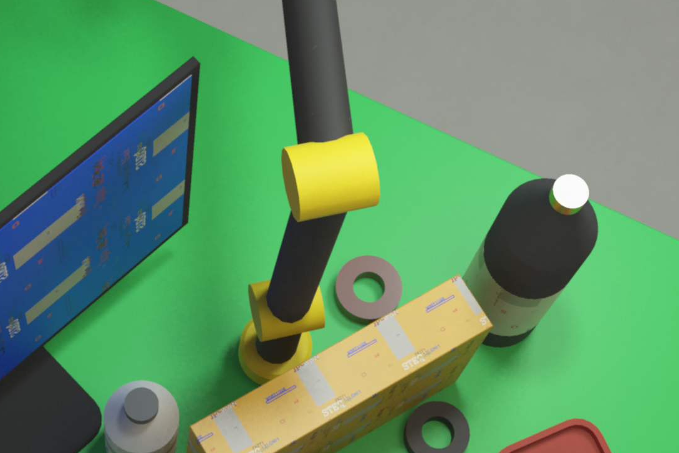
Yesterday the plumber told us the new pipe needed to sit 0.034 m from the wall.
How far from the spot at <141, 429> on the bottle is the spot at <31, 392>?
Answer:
around 0.169 m
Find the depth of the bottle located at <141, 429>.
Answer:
around 1.457 m
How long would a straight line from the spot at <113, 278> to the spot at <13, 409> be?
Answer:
around 0.166 m
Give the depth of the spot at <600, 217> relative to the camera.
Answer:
around 1.718 m
